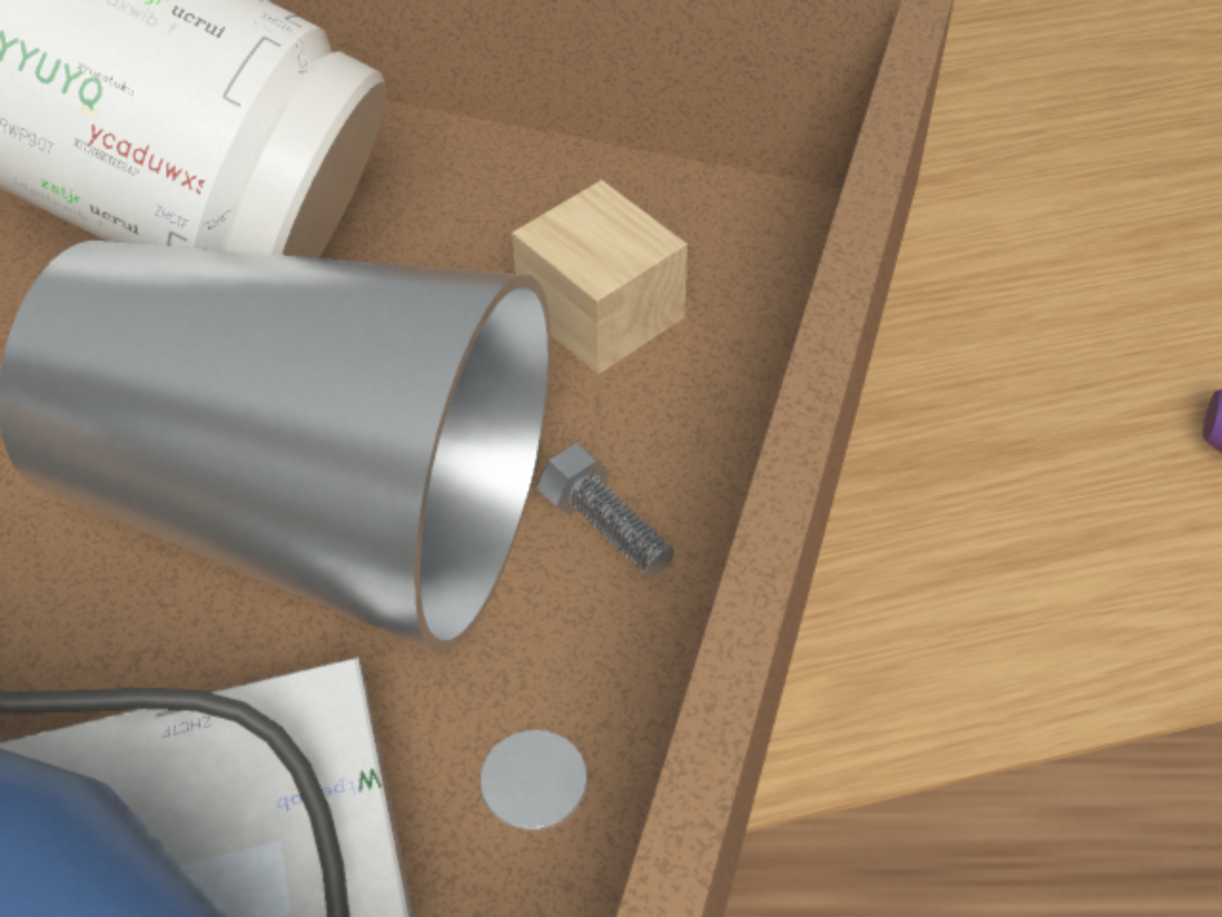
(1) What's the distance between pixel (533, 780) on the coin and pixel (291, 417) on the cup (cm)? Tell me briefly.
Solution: I get 10 cm.
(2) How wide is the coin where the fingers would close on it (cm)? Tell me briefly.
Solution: Maybe 2.4 cm.
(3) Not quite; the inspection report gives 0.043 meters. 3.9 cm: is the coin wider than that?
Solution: yes
